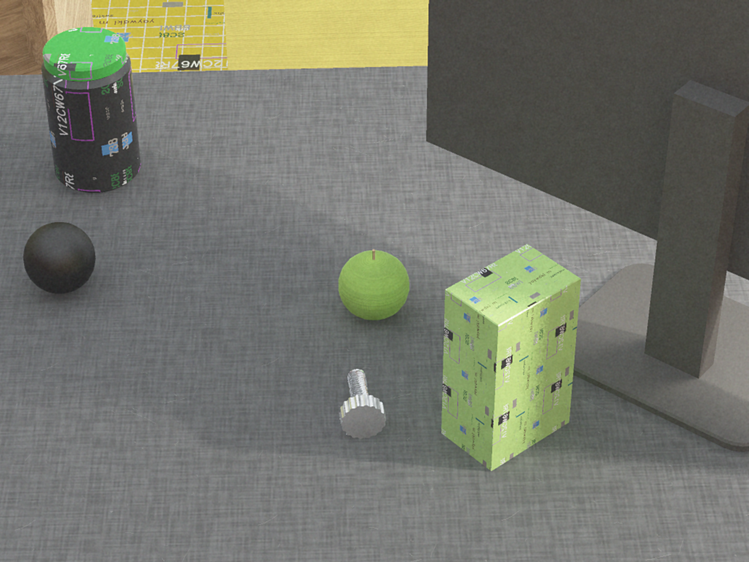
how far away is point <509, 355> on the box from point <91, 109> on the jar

about 0.54 m

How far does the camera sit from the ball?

about 1.75 m

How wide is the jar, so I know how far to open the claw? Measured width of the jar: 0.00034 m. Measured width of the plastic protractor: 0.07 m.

It looks closer to 0.09 m, so I'd double-check that 0.00034 m.

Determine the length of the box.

about 0.18 m

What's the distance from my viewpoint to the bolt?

about 1.61 m

